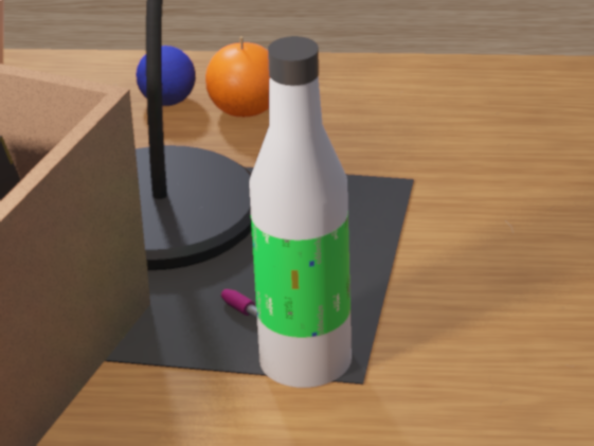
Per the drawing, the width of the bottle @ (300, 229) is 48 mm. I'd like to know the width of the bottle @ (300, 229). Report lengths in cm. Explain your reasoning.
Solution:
Physical span: about 4.8 cm (your figure)
There's nothing to calculate: the width is 4.8 cm.
